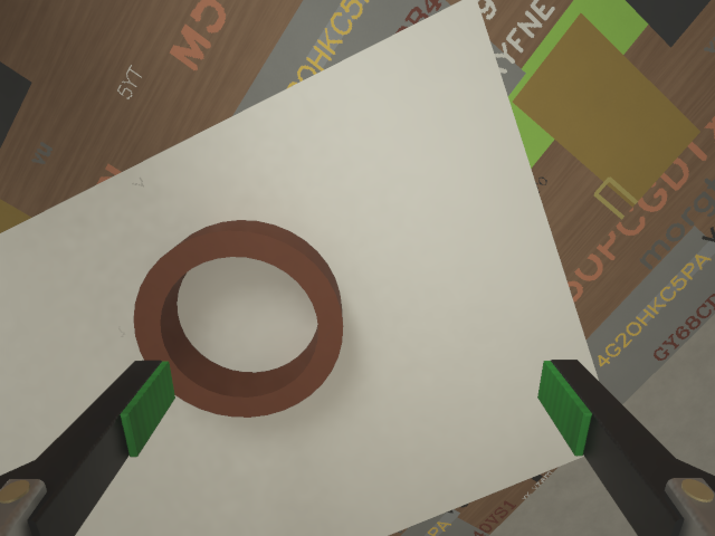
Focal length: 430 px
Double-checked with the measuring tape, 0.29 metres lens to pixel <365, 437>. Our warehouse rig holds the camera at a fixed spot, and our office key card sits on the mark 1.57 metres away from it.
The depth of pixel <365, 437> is 0.29 metres.
